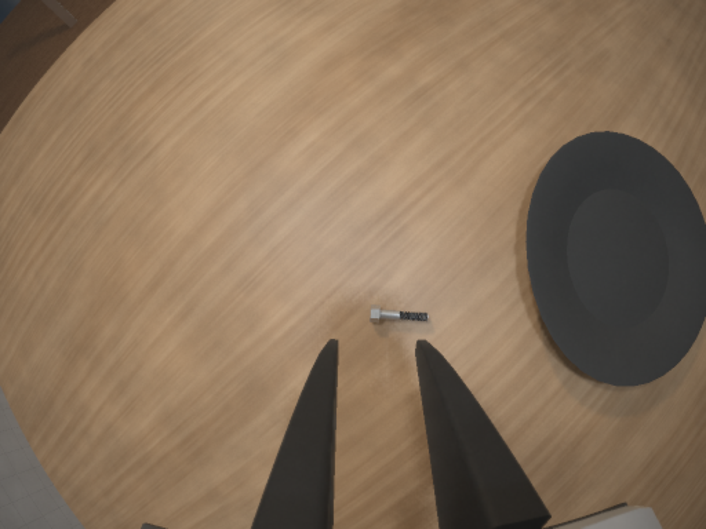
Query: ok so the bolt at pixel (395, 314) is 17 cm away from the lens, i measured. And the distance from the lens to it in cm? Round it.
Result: 17 cm
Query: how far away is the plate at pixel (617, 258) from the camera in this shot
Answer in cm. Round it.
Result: around 17 cm
